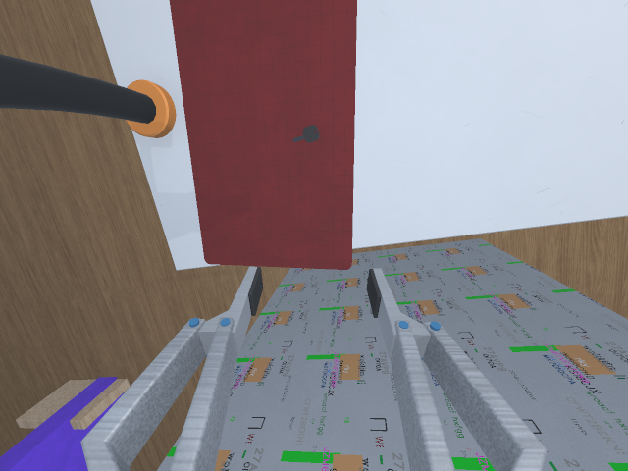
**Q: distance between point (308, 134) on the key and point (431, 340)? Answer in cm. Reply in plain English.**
Roughly 37.1 cm in a straight line.

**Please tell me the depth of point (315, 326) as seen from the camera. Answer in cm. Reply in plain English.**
Roughly 77.6 cm.

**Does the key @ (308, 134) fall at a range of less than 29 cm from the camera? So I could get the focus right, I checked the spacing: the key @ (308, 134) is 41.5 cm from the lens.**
No.

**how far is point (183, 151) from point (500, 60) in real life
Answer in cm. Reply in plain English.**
I get 52 cm.

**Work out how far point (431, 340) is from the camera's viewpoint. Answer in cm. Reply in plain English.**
11.9 cm.

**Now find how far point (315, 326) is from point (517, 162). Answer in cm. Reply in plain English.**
It comes to 63.4 cm.

